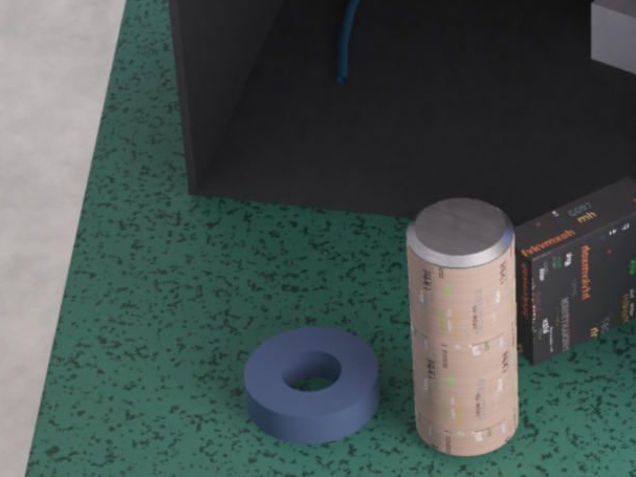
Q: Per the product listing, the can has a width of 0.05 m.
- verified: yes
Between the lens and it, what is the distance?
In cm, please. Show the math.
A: Physical size ≈ 5.0 cm (as stated)
Edges: (411, 329), (516, 326)
Size in the image = sqrt((516 - 411)^2 + (329 - 326)^2) = 105 px
Focal length ≈ 2810 px
Depth = focal length * physical size / size in the image = 2810 * 5.0 / 105 = 133.8 cm
